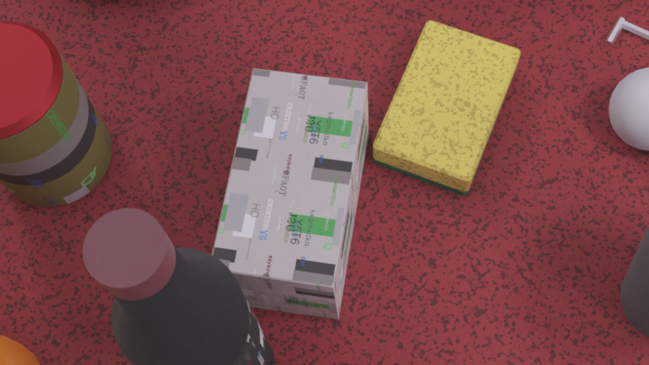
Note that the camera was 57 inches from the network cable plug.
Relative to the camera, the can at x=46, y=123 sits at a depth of 19 inches.
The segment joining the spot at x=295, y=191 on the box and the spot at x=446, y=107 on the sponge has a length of 5 inches.
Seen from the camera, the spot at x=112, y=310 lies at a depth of 16 inches.
